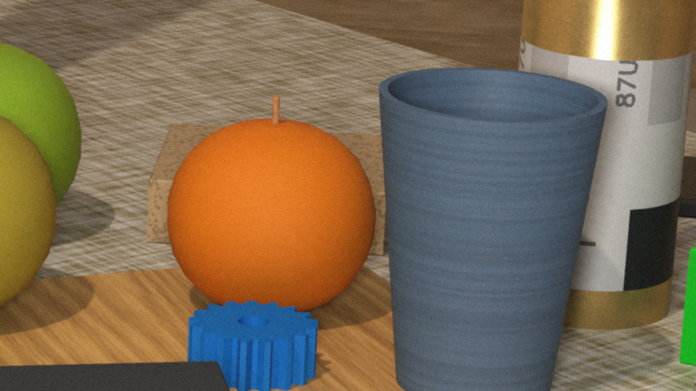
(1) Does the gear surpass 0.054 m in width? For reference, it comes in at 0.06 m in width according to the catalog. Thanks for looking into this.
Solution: yes
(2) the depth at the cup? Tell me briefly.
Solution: 1.079 m.
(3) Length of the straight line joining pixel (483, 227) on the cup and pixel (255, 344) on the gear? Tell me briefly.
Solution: I get 0.124 m.
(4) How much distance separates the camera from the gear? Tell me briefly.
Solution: 1.117 m.
